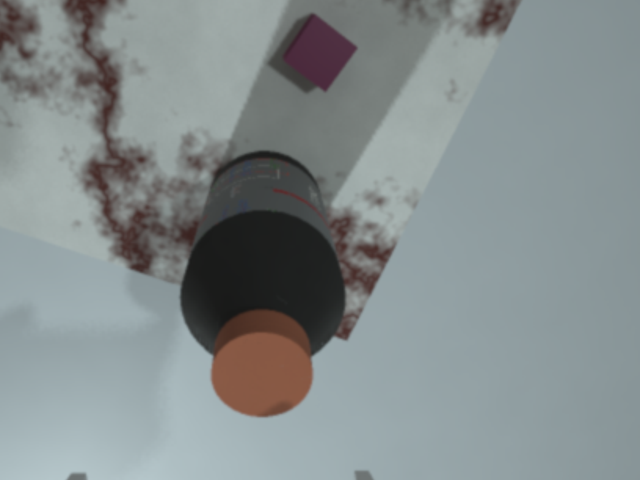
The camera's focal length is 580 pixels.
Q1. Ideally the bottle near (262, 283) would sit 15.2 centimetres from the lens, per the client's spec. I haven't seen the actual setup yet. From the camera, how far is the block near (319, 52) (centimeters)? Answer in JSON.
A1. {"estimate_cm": 25.3}

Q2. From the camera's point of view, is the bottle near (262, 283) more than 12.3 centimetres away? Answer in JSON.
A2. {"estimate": true}

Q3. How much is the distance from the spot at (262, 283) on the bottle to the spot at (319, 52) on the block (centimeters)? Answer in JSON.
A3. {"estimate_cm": 12}

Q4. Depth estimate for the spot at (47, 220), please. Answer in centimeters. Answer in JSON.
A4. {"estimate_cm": 29.5}

